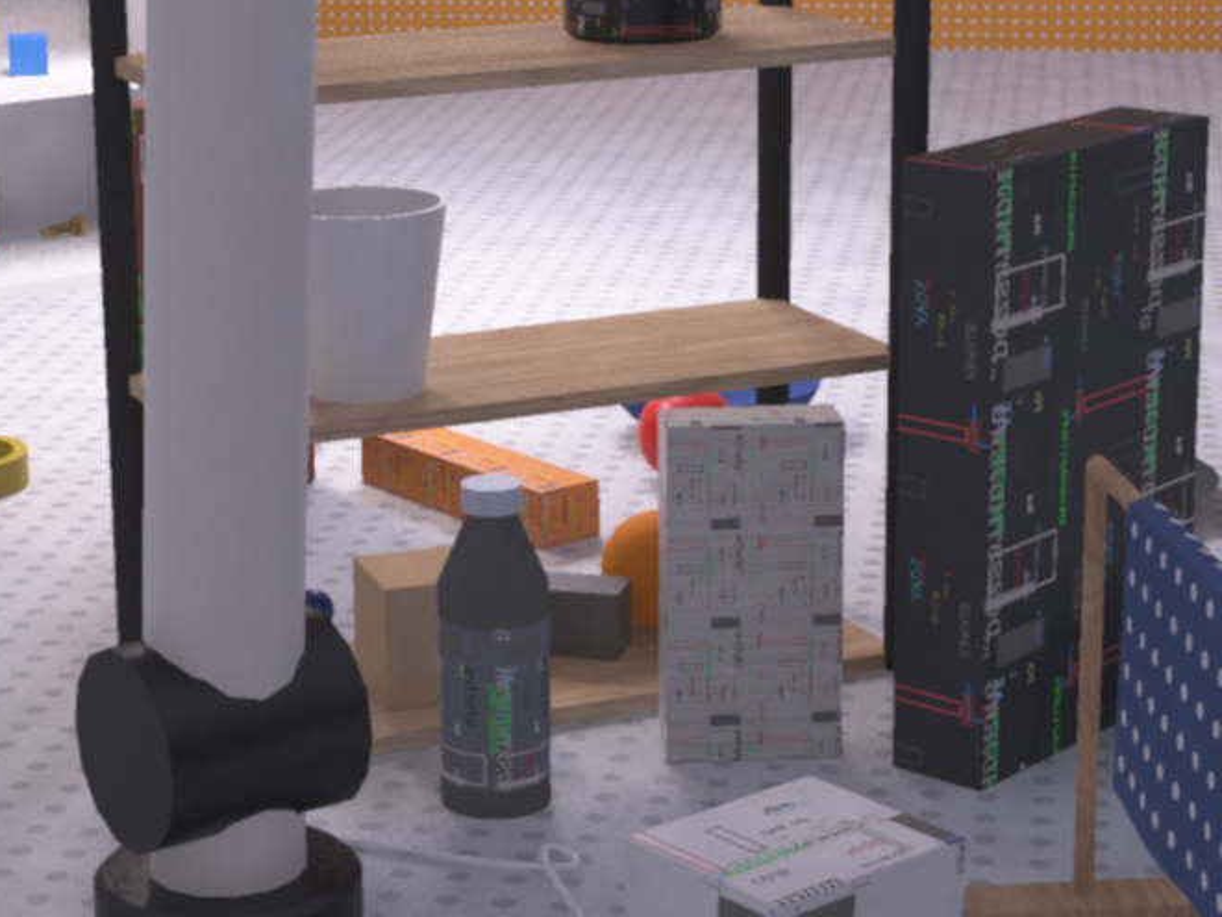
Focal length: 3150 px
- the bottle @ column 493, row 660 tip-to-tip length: 0.17 metres
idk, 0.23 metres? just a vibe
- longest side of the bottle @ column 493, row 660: 0.17 metres
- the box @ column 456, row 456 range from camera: 2.06 metres
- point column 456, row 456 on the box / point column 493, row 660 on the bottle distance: 0.53 metres
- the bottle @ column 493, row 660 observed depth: 1.53 metres
